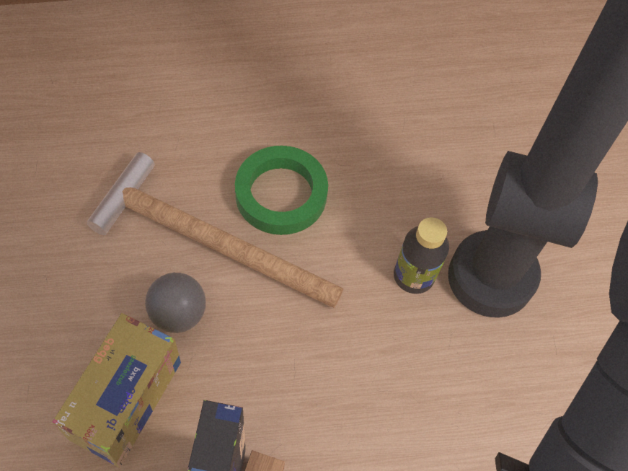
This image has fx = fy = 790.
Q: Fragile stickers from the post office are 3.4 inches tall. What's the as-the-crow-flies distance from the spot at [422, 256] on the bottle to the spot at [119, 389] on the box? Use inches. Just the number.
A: 13.5
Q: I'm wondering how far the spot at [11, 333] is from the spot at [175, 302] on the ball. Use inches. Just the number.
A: 7.9
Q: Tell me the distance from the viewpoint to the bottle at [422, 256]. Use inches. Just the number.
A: 33.5
